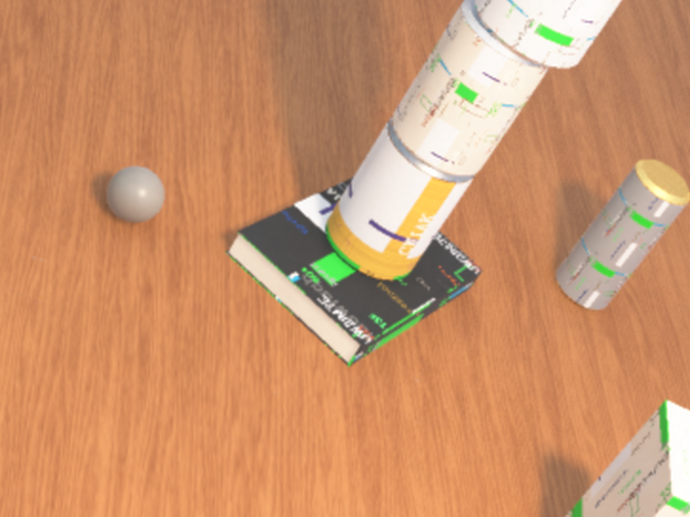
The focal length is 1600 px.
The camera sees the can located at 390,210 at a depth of 1157 mm.
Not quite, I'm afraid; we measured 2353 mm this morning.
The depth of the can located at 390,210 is 2353 mm.
